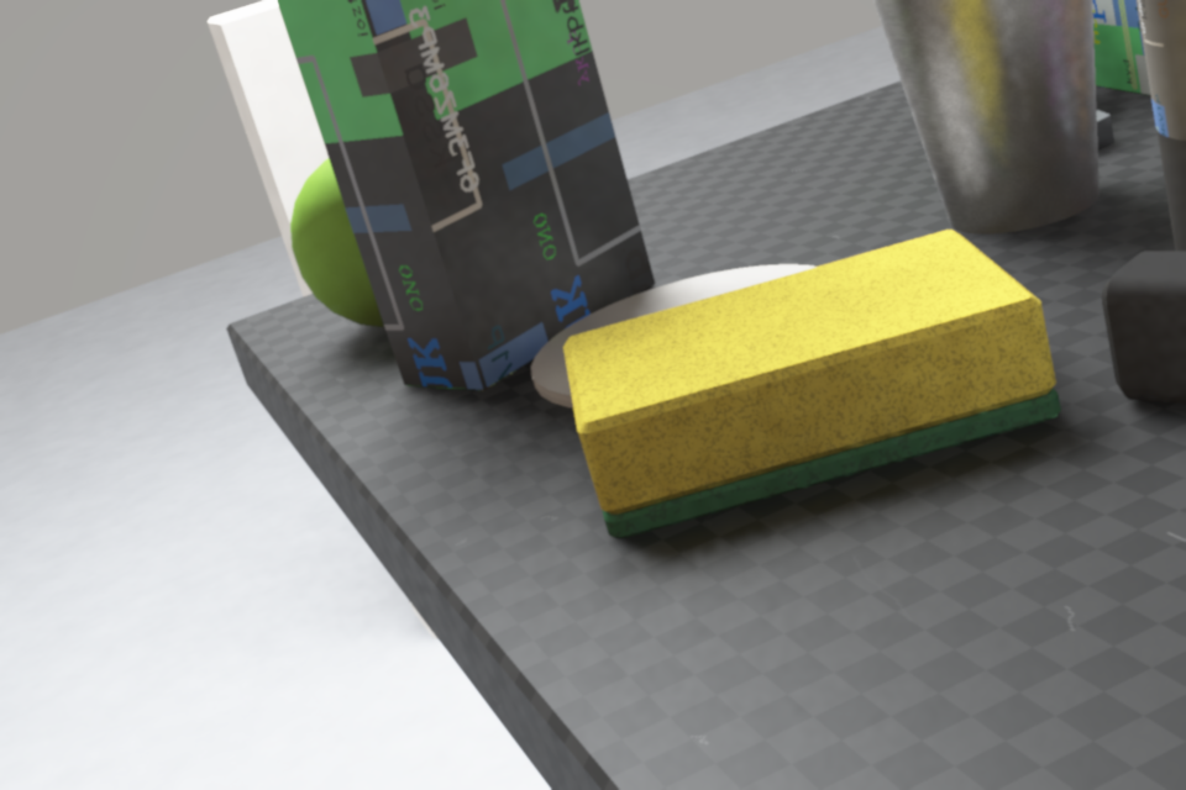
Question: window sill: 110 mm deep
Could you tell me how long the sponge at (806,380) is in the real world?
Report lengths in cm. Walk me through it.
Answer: Depth ~ 37.3 cm
Edge pixels: (580, 441), (1042, 312)
Apparent size = sqrt((1042 - 580)**2 + (441 - 312)**2) = 480 px
Focal length ~ 1630 px
Physical size = depth * apparent size / focal length = 37.3 * 480 / 1630 = 11.0 cm
